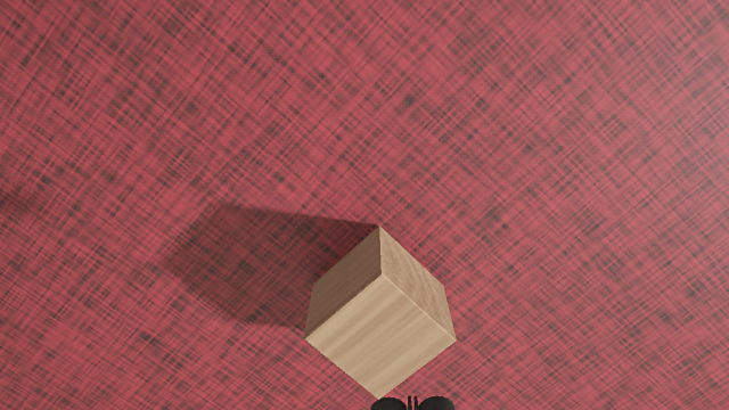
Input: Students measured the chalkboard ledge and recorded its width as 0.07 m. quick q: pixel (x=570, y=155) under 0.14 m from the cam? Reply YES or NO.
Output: NO
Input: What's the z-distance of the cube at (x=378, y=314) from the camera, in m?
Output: 0.17
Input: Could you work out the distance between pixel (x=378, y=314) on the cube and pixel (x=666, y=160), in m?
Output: 0.11
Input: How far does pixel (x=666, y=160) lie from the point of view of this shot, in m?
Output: 0.19
